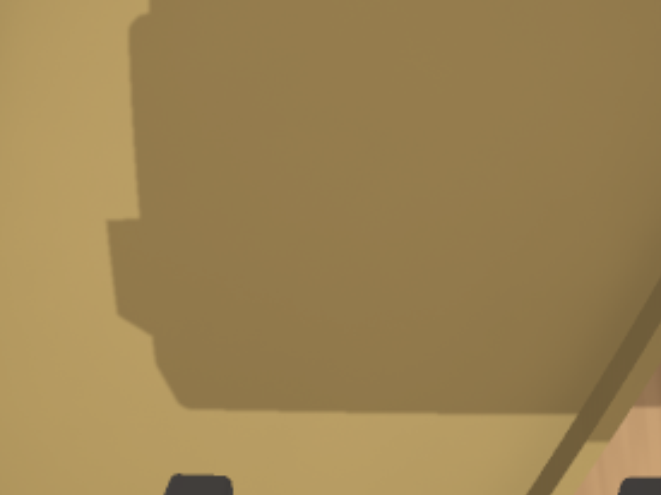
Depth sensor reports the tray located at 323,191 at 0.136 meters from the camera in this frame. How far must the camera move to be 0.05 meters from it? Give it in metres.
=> 0.086
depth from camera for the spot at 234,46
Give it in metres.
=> 0.129
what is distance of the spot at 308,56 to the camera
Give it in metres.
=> 0.129
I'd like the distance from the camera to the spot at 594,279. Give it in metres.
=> 0.138
